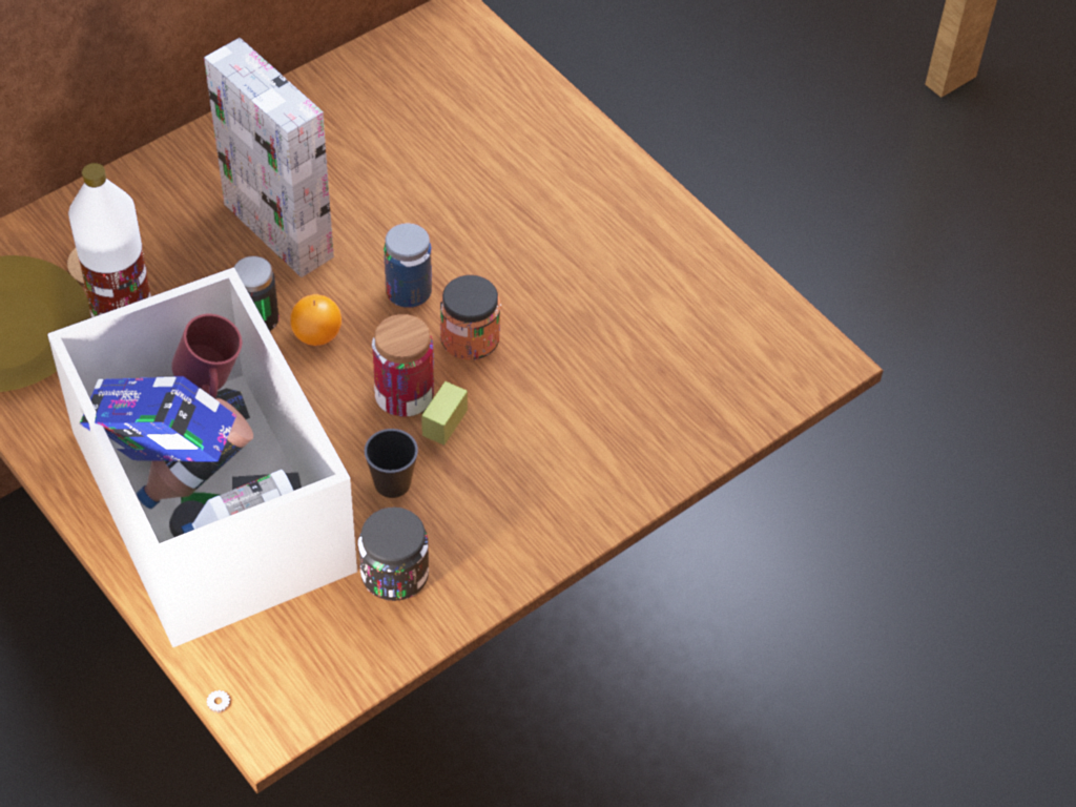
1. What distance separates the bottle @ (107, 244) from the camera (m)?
2.82m
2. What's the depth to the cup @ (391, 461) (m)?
2.86m
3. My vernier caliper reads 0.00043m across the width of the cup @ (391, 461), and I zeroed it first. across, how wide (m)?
It looks closer to 0.06m, so I'd double-check that 0.00043m.
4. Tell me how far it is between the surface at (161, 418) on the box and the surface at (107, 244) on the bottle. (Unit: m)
0.37m
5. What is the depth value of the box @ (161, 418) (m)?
2.56m
